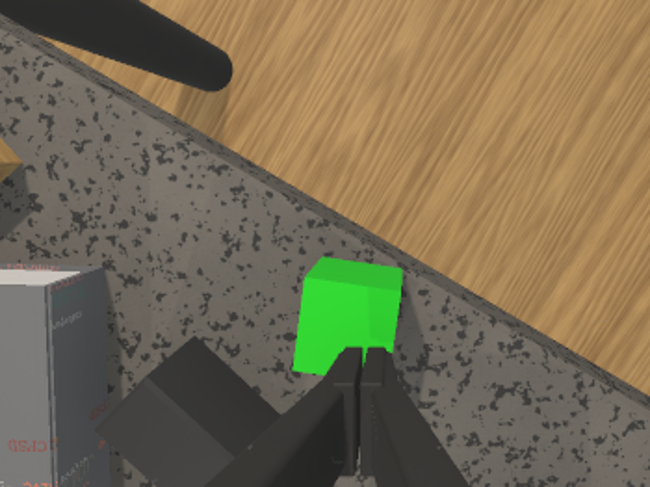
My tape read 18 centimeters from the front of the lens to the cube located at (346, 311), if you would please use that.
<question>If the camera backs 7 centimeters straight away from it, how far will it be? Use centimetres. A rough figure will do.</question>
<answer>25 centimeters</answer>
